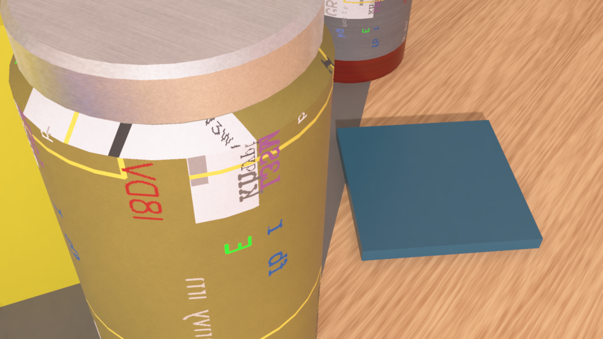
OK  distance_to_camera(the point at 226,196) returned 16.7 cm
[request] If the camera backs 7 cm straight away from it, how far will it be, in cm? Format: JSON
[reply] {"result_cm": 23.7}
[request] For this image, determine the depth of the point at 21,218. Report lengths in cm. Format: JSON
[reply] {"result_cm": 26.6}
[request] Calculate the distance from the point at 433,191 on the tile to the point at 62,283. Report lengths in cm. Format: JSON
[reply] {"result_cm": 18.1}
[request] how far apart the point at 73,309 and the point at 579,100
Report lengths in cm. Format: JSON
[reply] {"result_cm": 30.5}
